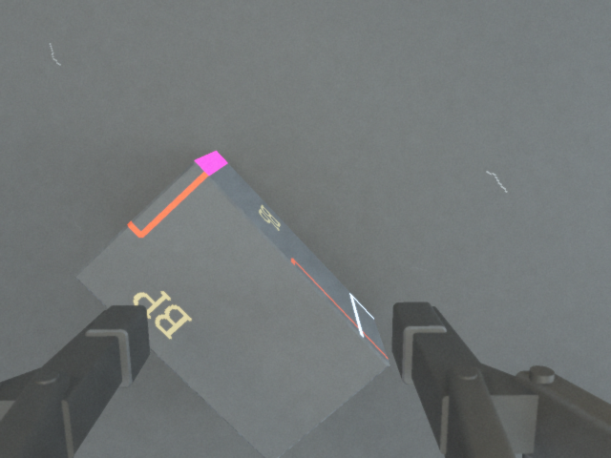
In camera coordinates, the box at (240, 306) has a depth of 0.171 metres.
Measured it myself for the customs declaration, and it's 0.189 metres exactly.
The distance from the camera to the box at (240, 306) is 0.189 metres.
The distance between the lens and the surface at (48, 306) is 0.24 metres.
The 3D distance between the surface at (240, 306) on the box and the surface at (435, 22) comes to 0.132 metres.
